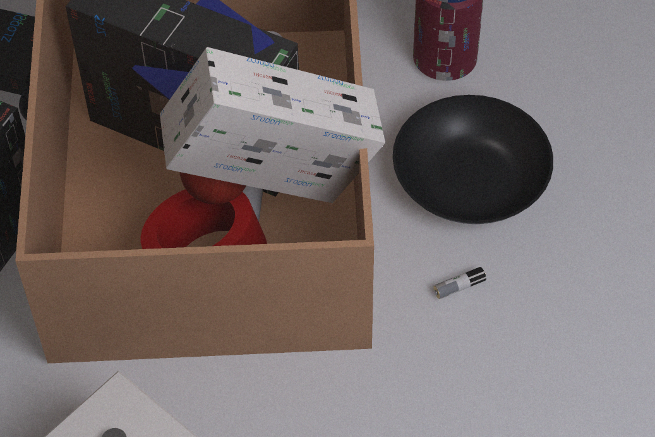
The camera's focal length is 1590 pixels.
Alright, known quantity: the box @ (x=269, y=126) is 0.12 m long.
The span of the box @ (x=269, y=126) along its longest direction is 0.12 m.
